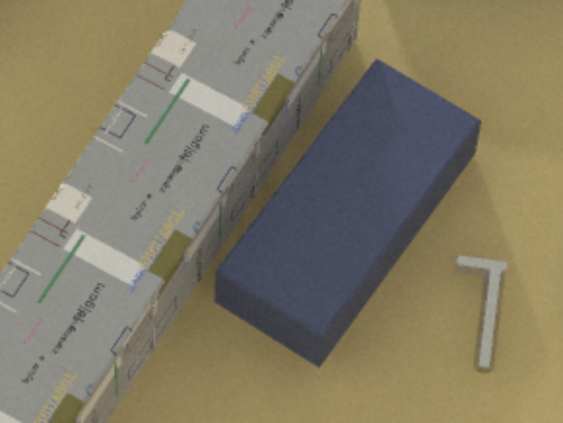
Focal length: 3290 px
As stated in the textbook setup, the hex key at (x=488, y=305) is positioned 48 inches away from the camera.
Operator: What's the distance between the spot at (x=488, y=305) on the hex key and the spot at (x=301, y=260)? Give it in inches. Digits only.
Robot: 2.9
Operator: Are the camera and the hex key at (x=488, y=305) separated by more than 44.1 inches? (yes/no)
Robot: Yes
